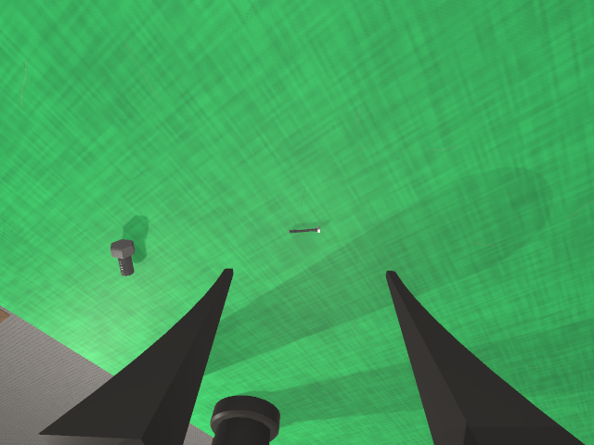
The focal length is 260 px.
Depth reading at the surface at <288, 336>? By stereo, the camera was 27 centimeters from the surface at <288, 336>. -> 27 centimeters from the camera.
